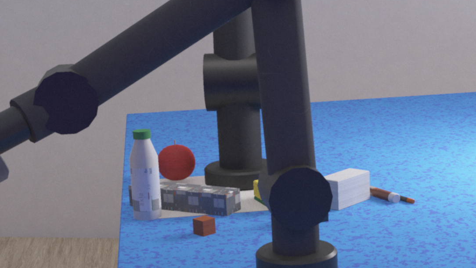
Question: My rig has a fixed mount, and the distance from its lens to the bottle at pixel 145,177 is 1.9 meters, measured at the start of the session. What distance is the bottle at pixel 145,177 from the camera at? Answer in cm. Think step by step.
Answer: Distance from the camera ≈ 190.0 cm (from the question)
Answer: 190.0 cm
